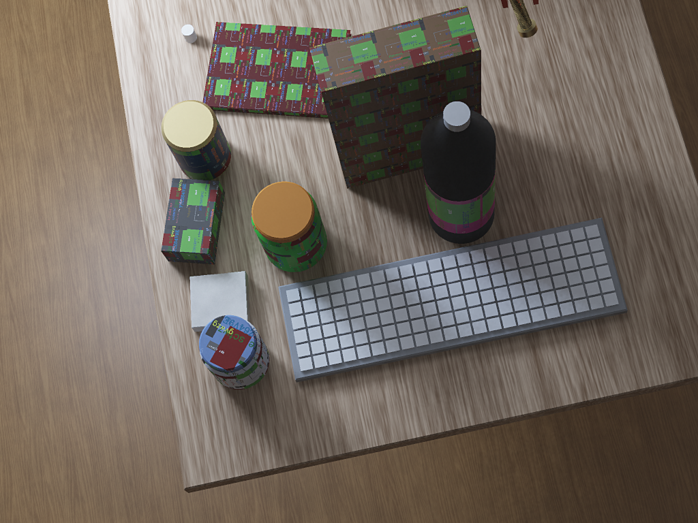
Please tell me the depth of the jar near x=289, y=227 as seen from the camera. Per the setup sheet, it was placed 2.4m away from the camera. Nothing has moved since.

That's 2.4m.

